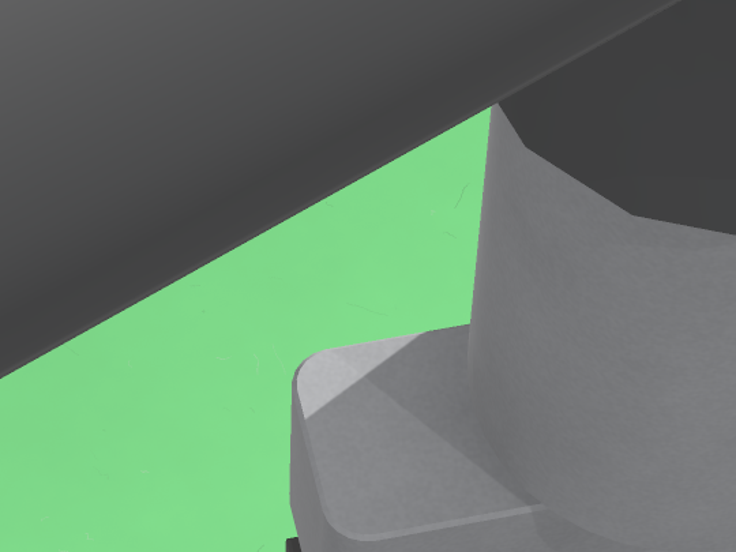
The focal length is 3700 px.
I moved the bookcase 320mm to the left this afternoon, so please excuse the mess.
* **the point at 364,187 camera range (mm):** 2080
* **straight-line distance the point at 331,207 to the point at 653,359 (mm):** 1652
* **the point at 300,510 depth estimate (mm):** 481
